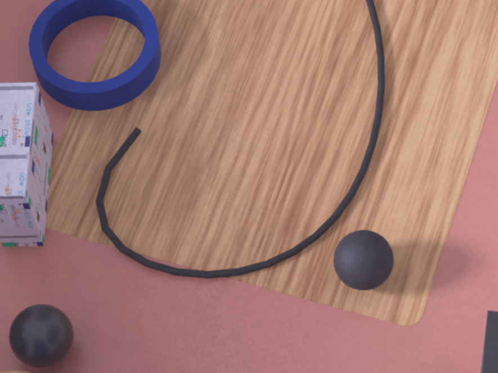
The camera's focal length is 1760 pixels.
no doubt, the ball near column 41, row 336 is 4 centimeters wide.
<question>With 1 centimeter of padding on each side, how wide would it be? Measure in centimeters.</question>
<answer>6 centimeters</answer>
